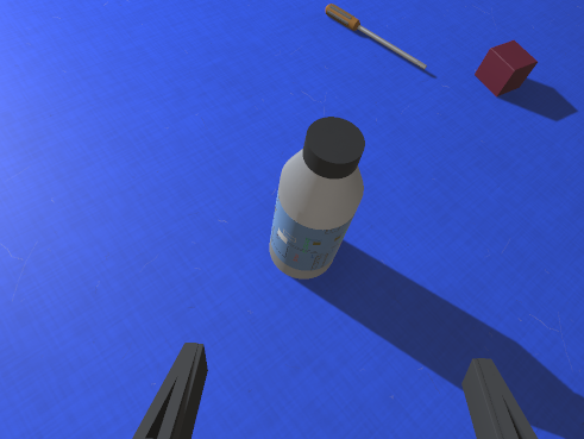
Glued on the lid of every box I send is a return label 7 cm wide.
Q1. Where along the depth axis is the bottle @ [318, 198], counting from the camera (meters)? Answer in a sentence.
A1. The bottle @ [318, 198] sits 0.232 meters from the camera.

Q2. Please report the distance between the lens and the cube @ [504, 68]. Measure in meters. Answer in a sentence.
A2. The cube @ [504, 68] has a depth from the camera of 0.412 meters.

